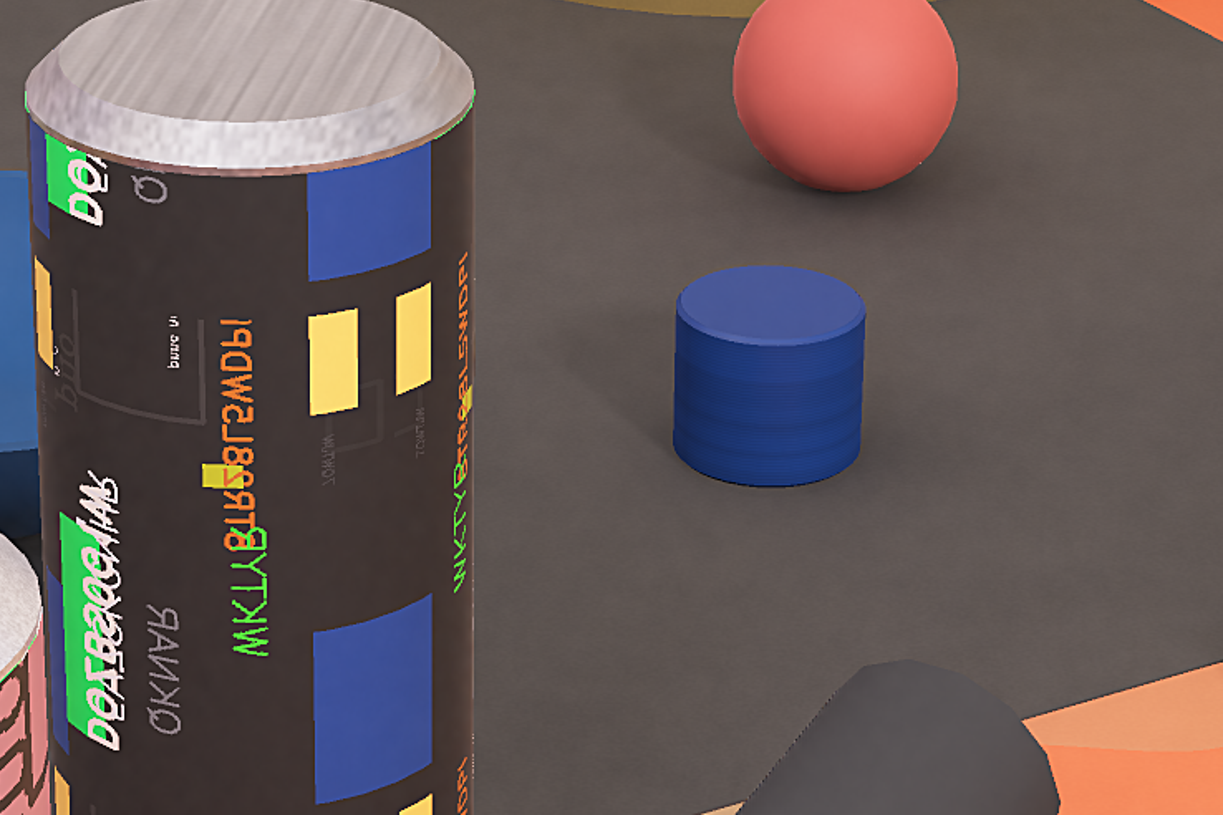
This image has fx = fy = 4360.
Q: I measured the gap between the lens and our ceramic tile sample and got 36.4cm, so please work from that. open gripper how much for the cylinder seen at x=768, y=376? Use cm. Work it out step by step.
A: Depth ≈ 71.3 cm
Opposite edges: (676, 374), (863, 378)
Size in pixels = √((863 − 676)² + (378 − 374)²) = 187 px
True size = depth × size in pixels ÷ focal length = 71.3 × 187 ÷ 4360 = 3.1 cm
